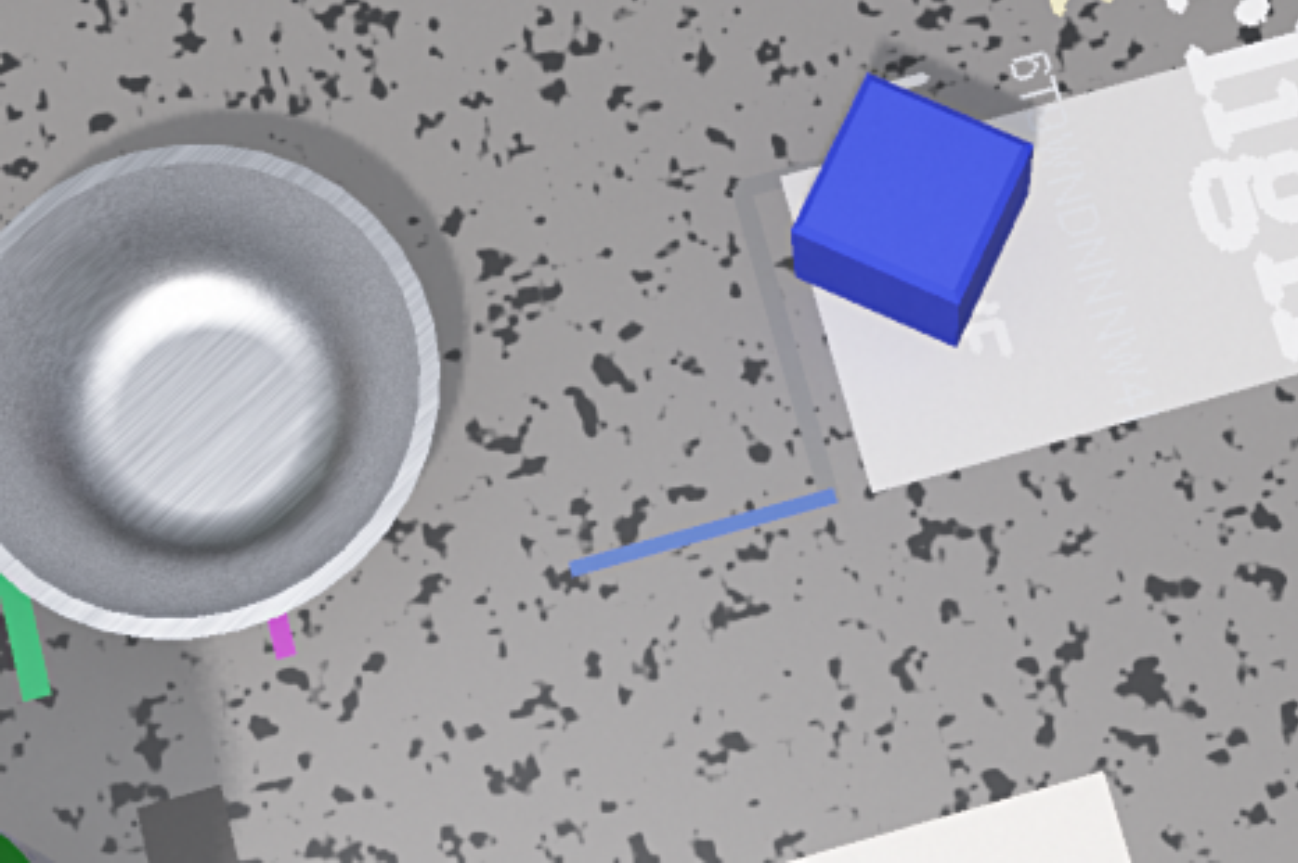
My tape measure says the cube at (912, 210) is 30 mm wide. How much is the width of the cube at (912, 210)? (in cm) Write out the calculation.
Real span ≈ 3.0 cm (given)
So the width is 3.0 cm.
